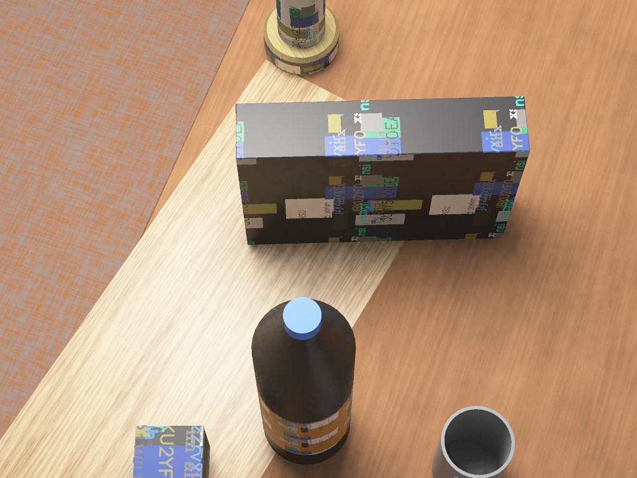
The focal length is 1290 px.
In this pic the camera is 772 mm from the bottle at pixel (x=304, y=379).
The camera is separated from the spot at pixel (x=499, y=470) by 857 mm.
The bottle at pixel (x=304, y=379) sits 772 mm from the camera.
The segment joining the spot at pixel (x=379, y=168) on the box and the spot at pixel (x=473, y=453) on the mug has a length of 222 mm.
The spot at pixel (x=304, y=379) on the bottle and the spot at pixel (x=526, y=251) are 300 mm apart.
